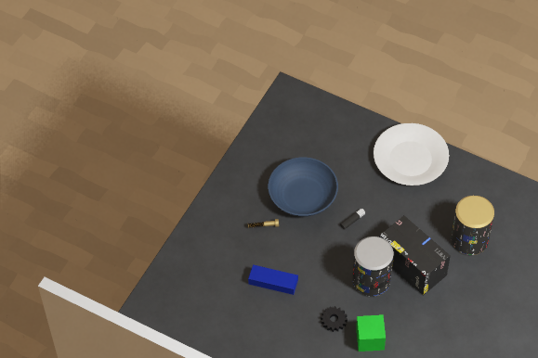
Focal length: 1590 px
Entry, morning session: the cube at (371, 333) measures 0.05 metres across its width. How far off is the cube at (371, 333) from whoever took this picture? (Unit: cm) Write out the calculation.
Physical size ~ 5.0 cm (your figure)
Edge pixels: (357, 334), (384, 332)
Size in the image = sqrt((384 - 357)**2 + (334 - 332)**2) = 27 px
Distance = focal length * physical size / size in the image = 1590 * 5.0 / 27 = 294.4 cm
